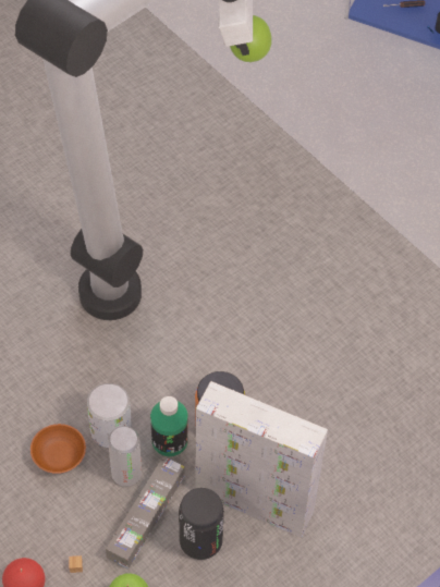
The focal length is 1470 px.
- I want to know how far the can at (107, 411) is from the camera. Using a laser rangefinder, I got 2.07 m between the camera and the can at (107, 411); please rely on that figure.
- 2.07 m
